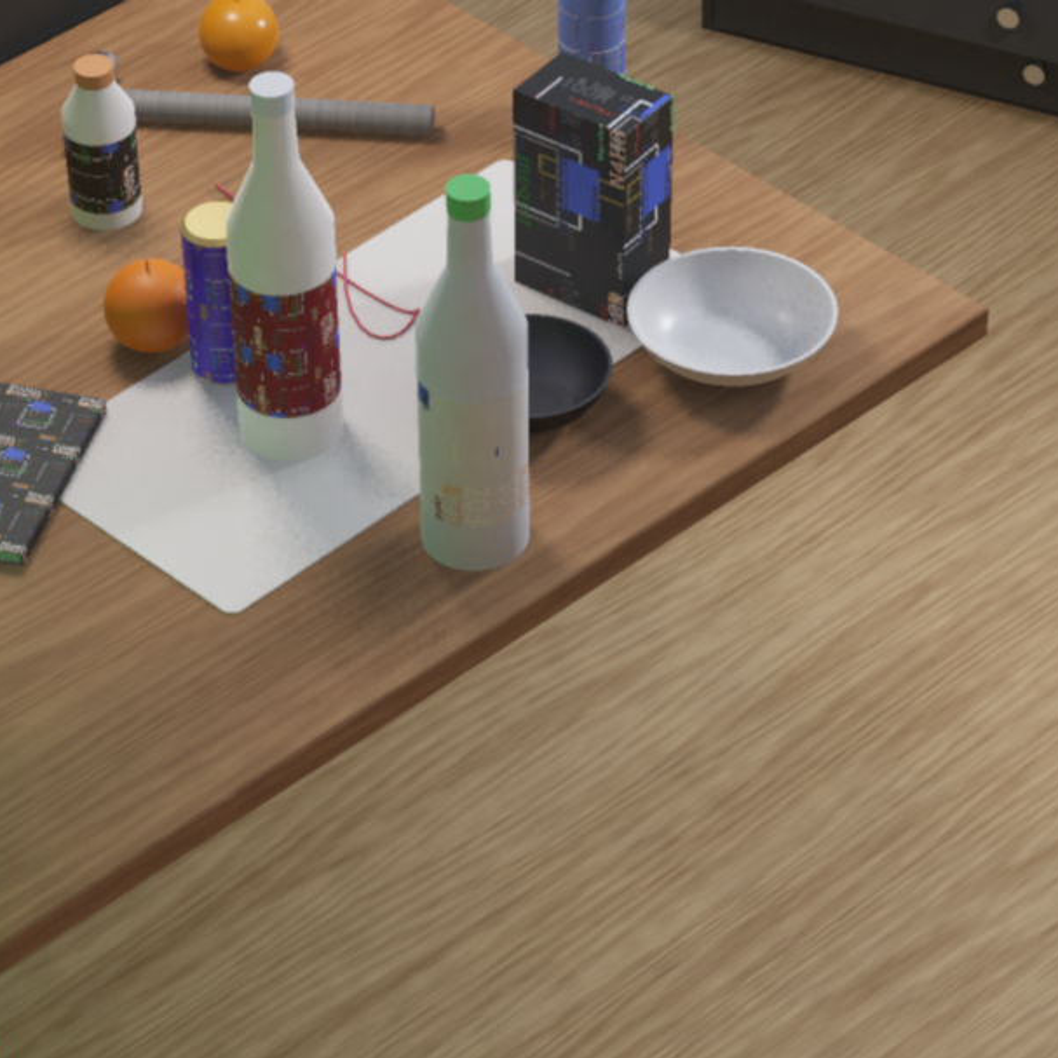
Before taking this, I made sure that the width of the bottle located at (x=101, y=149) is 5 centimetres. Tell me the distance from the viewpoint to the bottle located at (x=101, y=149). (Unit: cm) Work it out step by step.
Physical size: about 5.0 cm (as stated)
Edges: (66, 145), (135, 138)
Apparent size = sqrt((135 - 66)^2 + (145 - 138)^2) = 69 px
Focal length: about 4050 px
Depth = focal length * physical size / apparent size = 4050 * 5.0 / 69 = 293.5 cm
